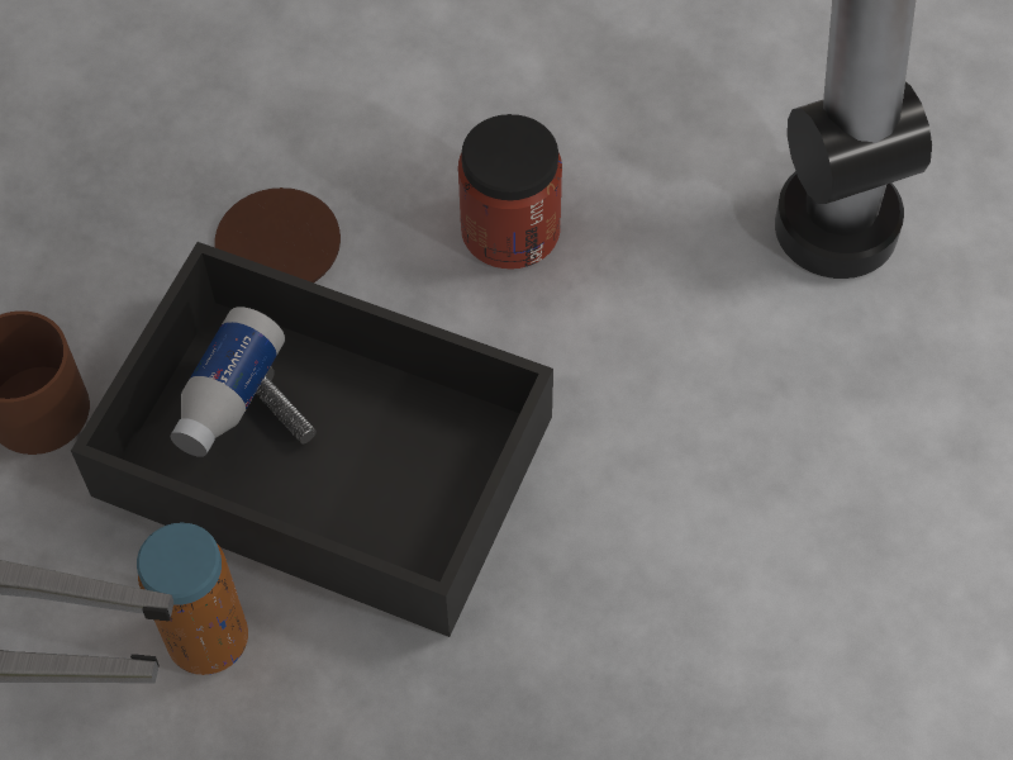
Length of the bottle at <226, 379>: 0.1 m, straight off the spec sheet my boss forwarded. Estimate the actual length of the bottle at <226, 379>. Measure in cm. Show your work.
Real size = 10.0 cm (as stated)
Answer: 10.0 cm
